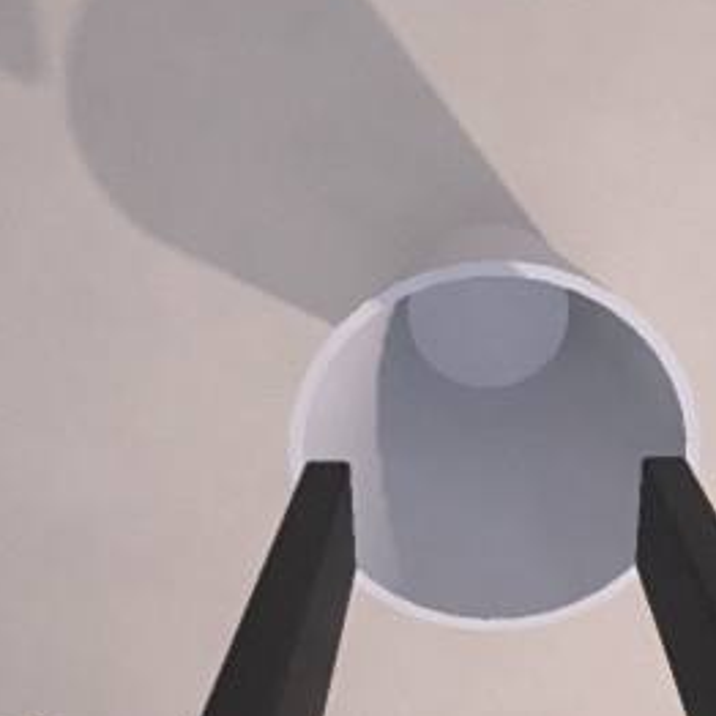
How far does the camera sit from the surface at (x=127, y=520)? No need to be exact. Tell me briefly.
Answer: Seen from the camera, the surface at (x=127, y=520) lies at a depth of 29 cm.
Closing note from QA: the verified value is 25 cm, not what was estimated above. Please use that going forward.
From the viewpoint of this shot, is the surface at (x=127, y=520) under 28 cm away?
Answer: yes
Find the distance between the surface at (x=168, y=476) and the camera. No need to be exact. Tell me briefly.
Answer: Along the camera's viewing axis, the surface at (x=168, y=476) is 24 cm out.
